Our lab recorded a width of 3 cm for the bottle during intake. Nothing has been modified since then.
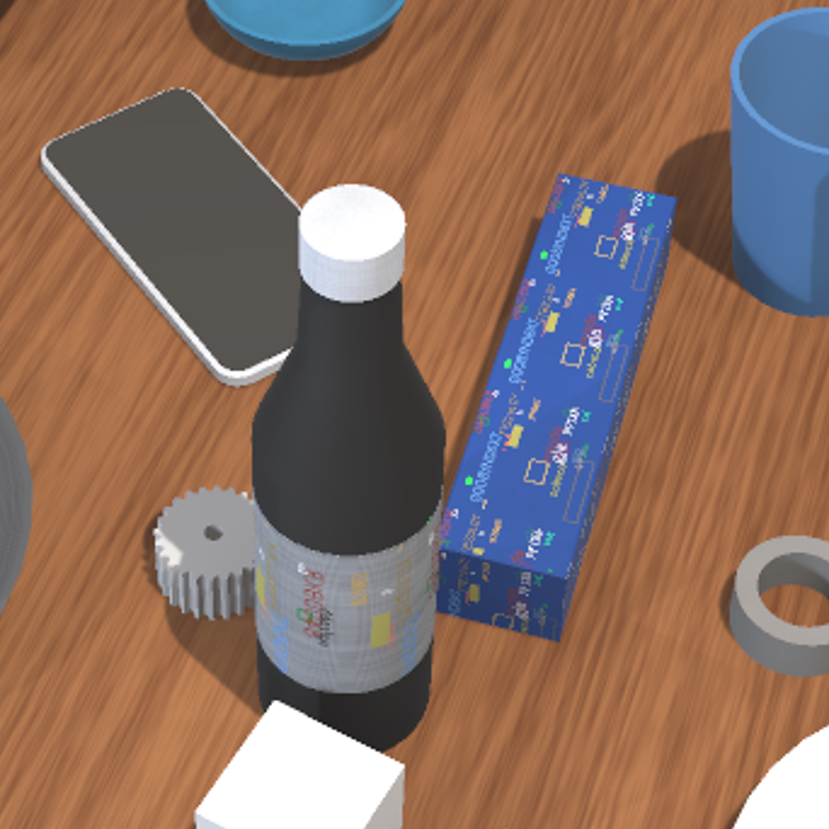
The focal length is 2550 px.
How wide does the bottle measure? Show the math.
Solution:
Actual span = 3.0 cm (from the question)
So the width is 3.0 cm.
